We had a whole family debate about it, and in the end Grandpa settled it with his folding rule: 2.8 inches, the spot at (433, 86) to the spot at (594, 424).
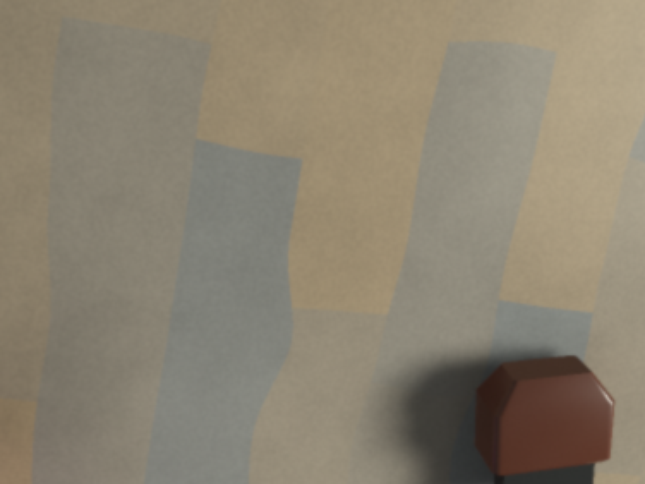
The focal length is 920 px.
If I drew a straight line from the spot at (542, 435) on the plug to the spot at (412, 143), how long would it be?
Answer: It comes to 2.4 inches.
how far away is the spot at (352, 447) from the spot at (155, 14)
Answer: I get 3.5 inches.
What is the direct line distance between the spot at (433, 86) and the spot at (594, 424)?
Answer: 2.8 inches
